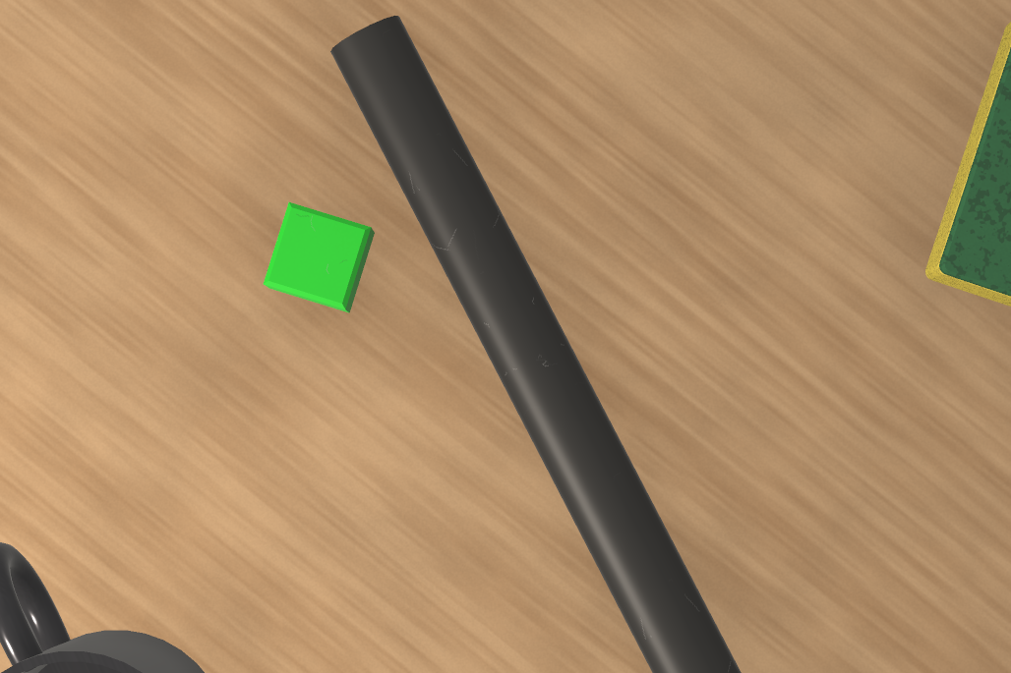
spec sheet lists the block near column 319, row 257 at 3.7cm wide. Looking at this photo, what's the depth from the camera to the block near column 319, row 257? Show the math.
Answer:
Real span ≈ 3.7 cm (from the question)
Edges: (275, 243), (362, 270)
Span in pixels = √((362 − 275)² + (270 − 243)²) = 91 px
Focal length ≈ 2890 px
Distance from the camera = focal length × real span / span in pixels = 2890 × 3.7 / 91 = 117.5 cm
